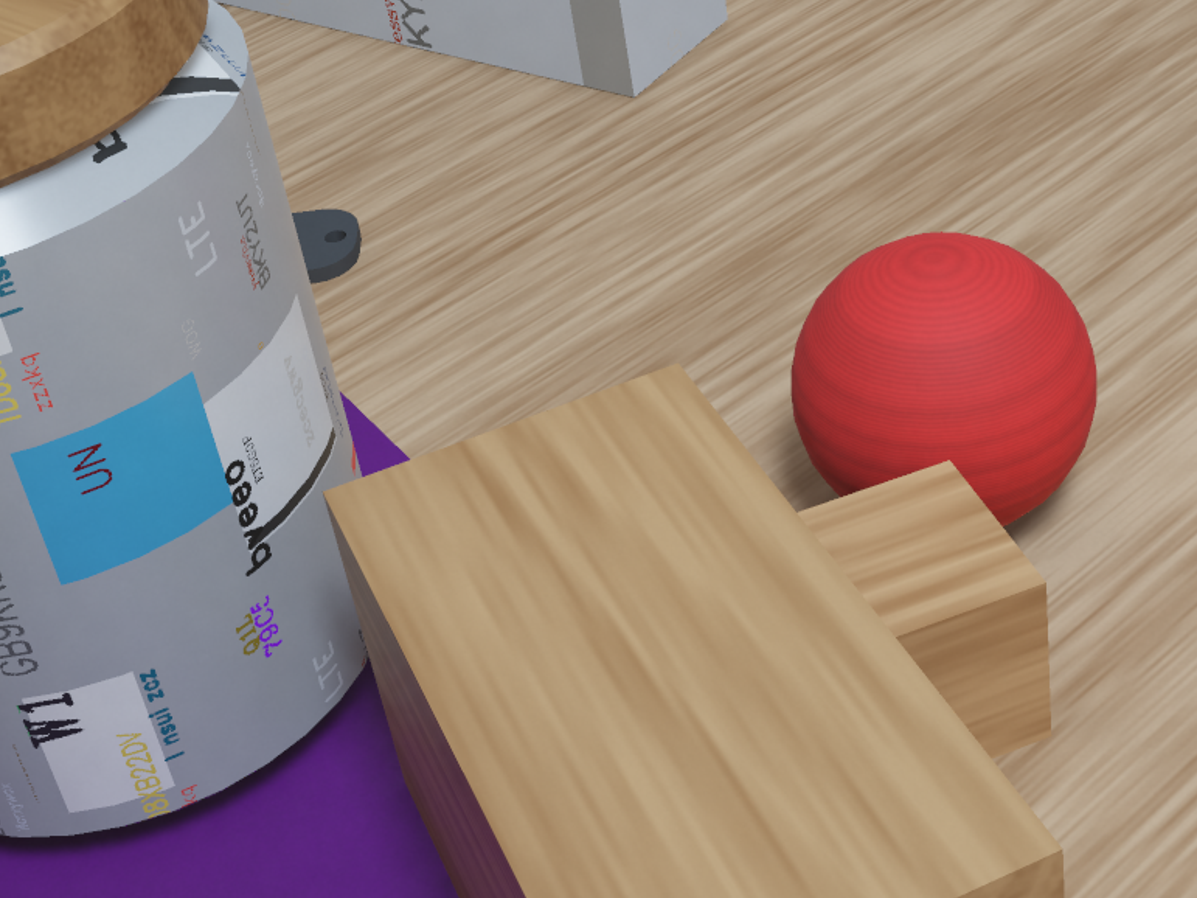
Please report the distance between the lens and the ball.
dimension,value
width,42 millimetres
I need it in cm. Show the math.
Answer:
True size ≈ 4.2 cm (as stated)
Edge pixels: (795, 345), (1096, 400)
Size in the image = √((1096 - 795)² + (400 - 345)²) = 306 px
Focal length ≈ 2190 px
Distance = focal length · true size / size in the image = 2190 · 4.2 / 306 = 30.1 cm
